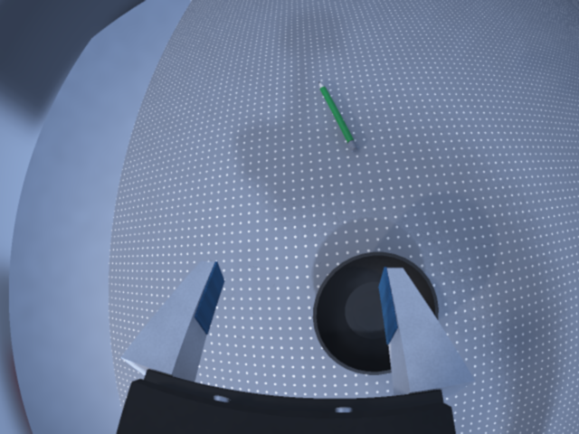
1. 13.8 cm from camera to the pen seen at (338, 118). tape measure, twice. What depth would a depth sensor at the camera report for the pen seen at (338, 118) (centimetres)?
13.8 cm
